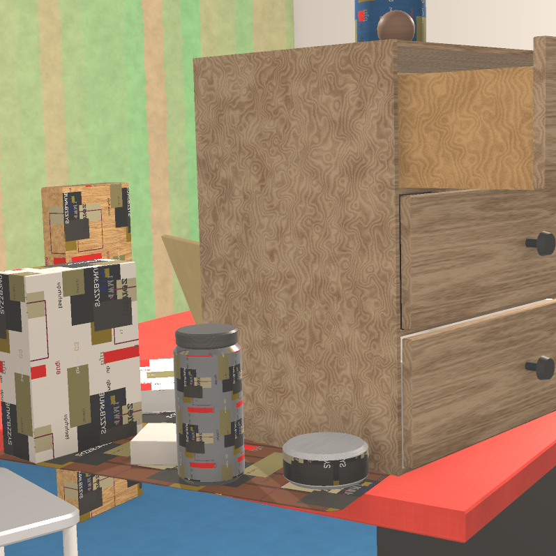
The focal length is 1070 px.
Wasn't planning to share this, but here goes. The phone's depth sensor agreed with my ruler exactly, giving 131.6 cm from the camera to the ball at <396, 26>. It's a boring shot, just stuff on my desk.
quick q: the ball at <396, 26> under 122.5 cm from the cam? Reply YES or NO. NO
